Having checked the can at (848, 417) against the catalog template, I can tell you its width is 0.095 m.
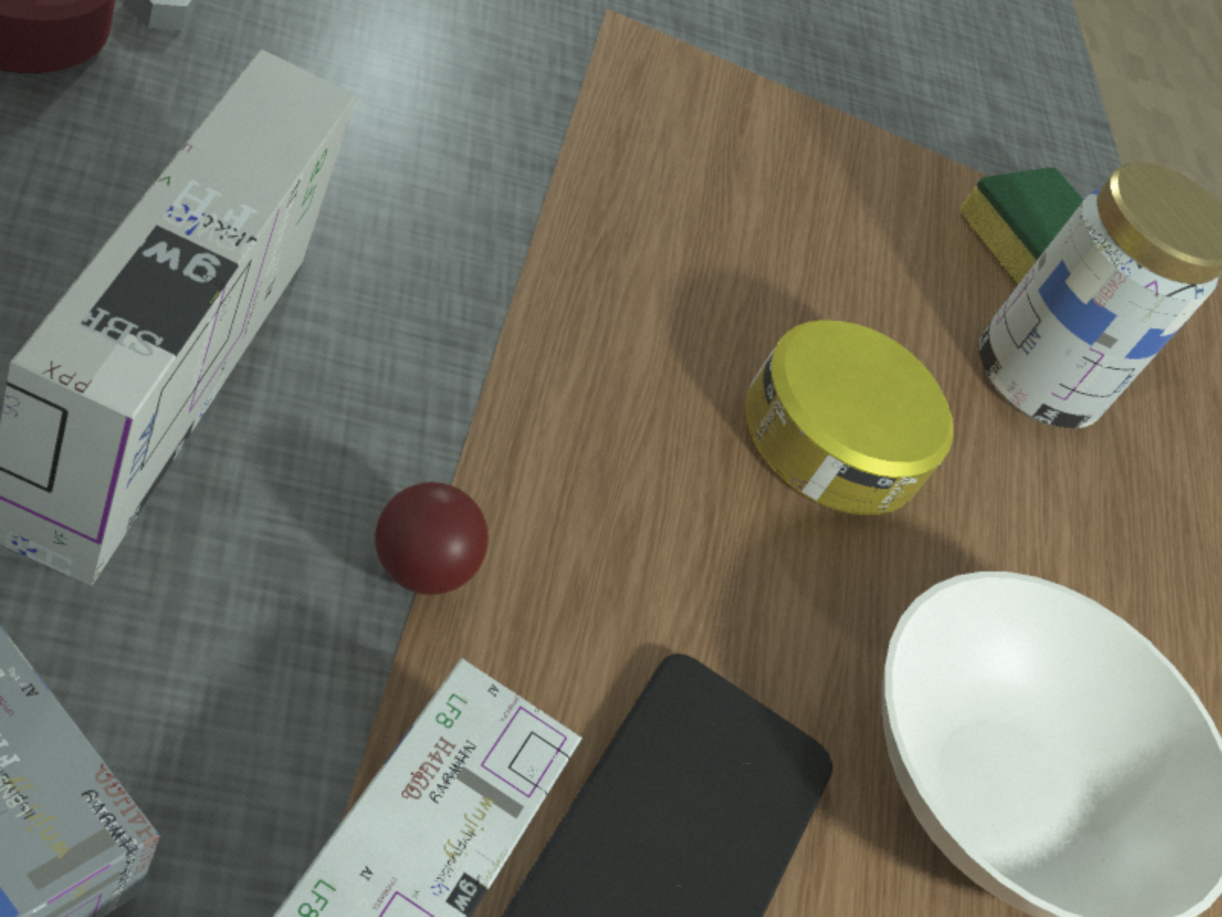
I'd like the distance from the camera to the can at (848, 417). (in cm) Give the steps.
True size ≈ 9.5 cm, as given
Opposite edges: (766, 362), (931, 473)
Size in pixels = √((931 - 766)² + (473 - 362)²) = 199 px
Focal length ≈ 1690 px
Depth = focal length · true size / size in pixels = 1690 · 9.5 / 199 = 80.7 cm
